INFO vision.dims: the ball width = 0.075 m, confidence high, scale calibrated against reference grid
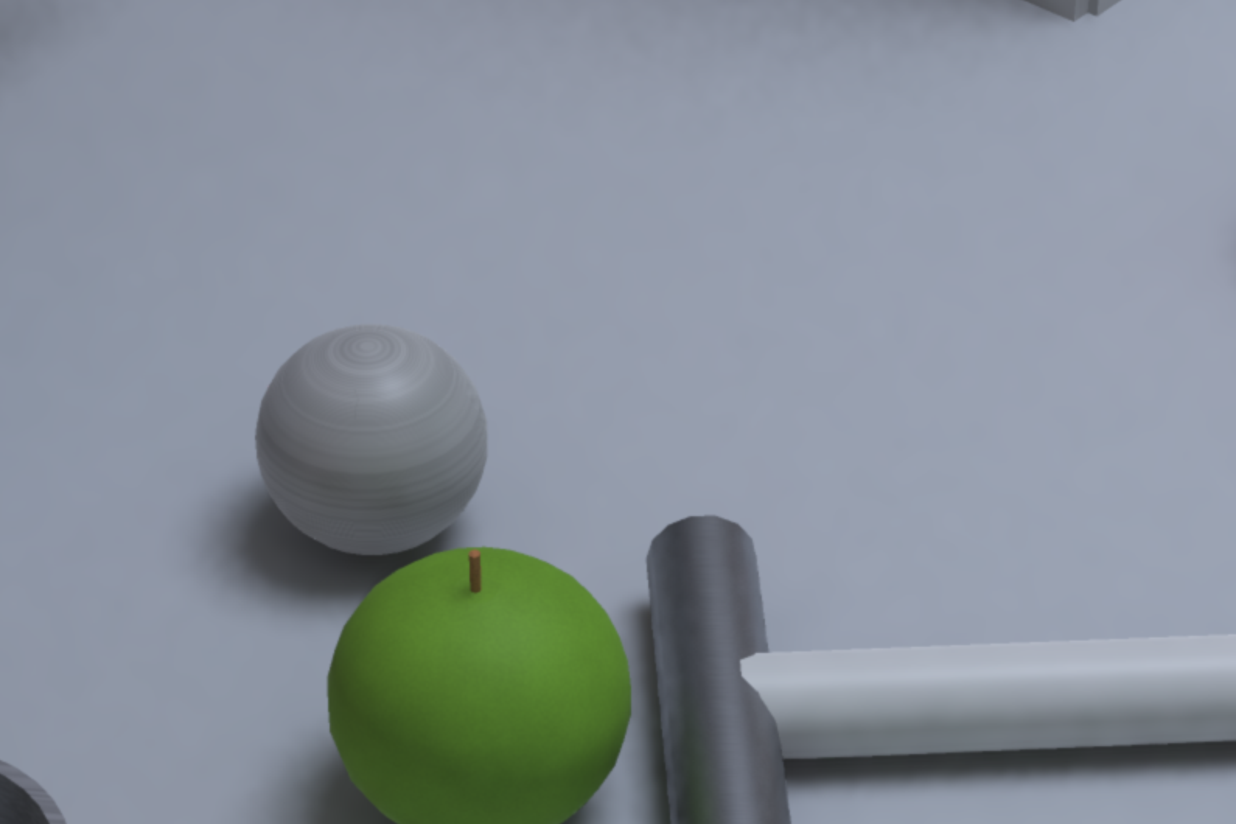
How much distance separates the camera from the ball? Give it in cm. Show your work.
True size = 7.5 cm (given)
Opposite edges: (280, 507), (463, 370)
Size in the image = sqrt((463 - 280)**2 + (507 - 370)**2) = 229 px
Focal length ~ 3630 px
Depth = focal length * true size / size in the image = 3630 * 7.5 / 229 = 118.9 cm
